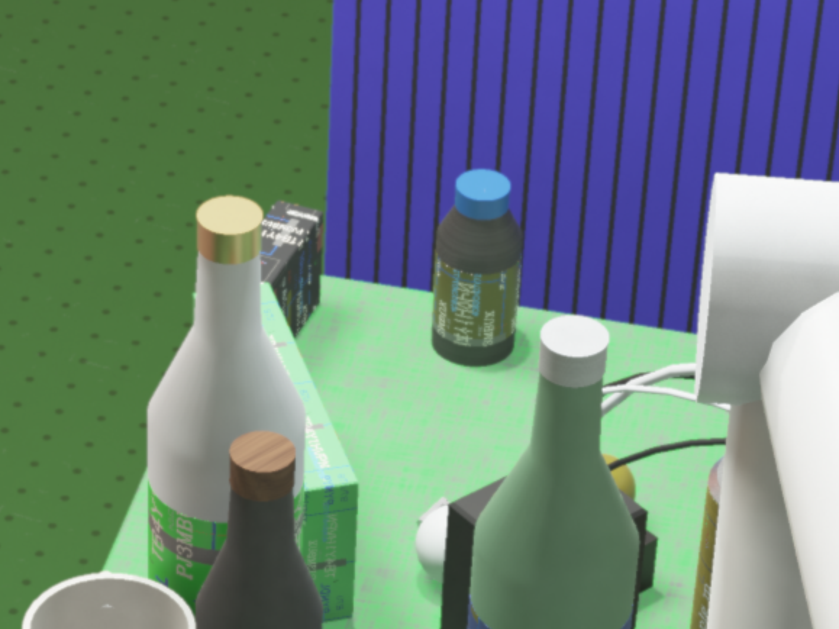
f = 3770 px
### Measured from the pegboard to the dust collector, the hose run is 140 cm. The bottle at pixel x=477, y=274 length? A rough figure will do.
12 cm

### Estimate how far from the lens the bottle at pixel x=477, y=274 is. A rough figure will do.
210 cm

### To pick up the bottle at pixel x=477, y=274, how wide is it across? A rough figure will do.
5 cm

